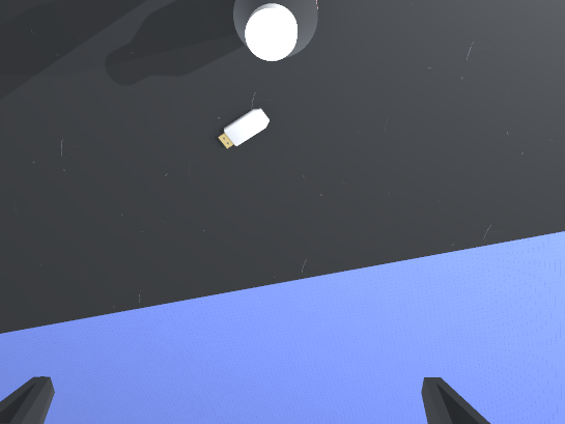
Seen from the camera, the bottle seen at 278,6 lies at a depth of 0.304 m.
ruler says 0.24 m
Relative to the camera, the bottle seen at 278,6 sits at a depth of 0.24 m.
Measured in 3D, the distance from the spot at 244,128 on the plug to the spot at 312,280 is 0.829 m.
